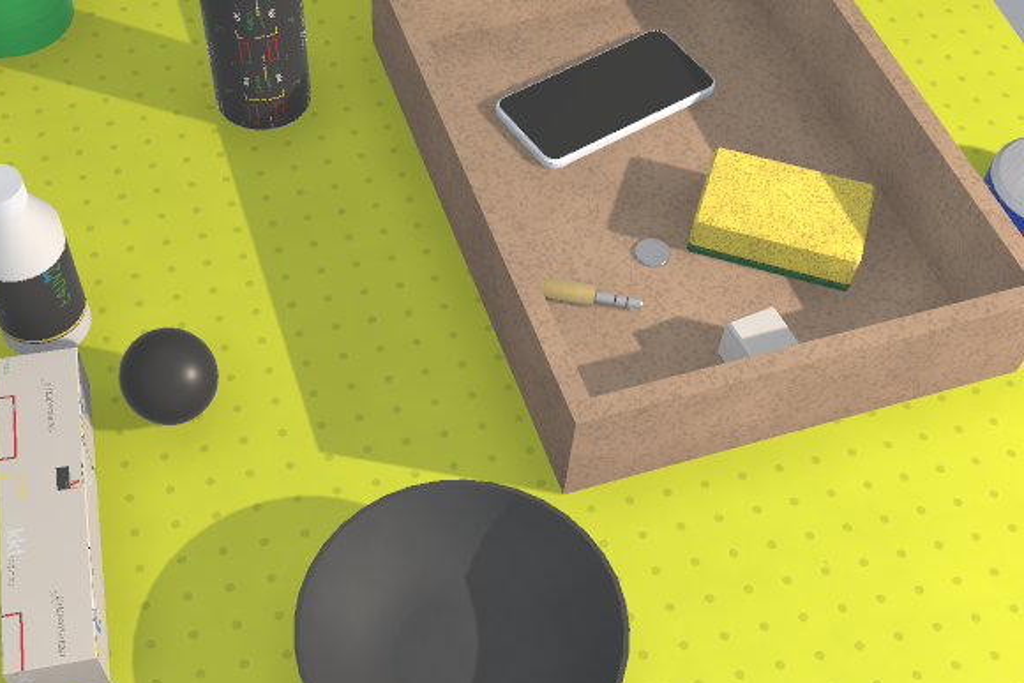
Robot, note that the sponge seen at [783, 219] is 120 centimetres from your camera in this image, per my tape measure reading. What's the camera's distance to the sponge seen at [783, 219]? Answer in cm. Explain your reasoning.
Depth = 120.0 cm (given)
So the depth is 120.0 cm.
